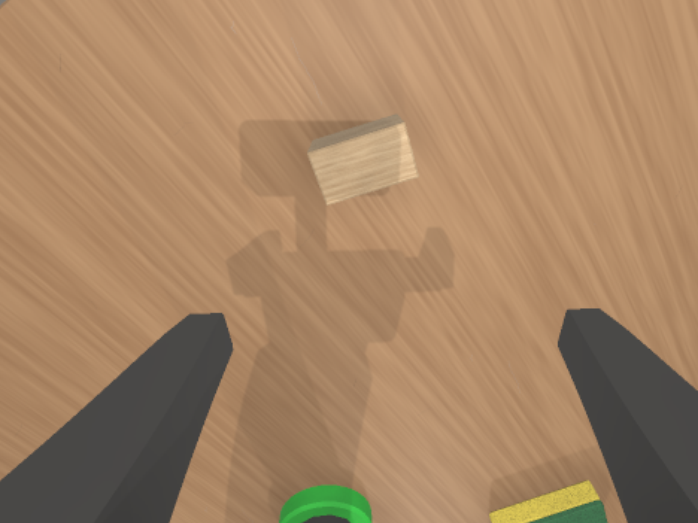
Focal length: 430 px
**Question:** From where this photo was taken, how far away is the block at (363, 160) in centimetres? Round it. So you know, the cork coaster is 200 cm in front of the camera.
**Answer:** 24 cm.

